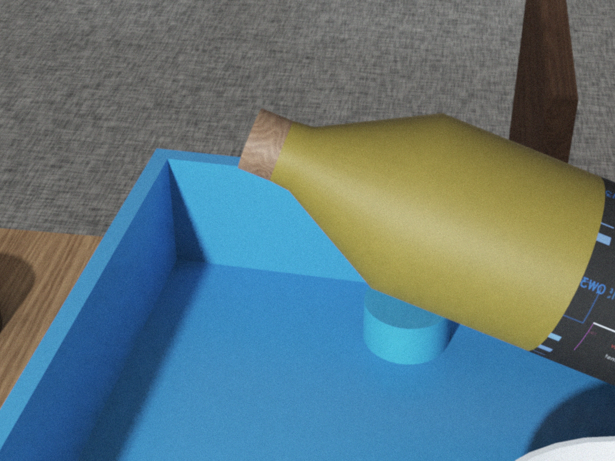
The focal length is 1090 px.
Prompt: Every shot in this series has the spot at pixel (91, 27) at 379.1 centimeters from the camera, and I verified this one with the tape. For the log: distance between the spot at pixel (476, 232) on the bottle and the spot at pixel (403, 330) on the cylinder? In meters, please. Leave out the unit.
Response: 0.15

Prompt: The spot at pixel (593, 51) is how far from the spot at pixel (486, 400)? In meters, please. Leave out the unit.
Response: 3.134

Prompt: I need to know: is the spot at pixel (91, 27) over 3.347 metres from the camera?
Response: Yes.

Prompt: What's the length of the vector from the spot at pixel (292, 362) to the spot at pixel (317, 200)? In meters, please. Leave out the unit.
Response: 0.161

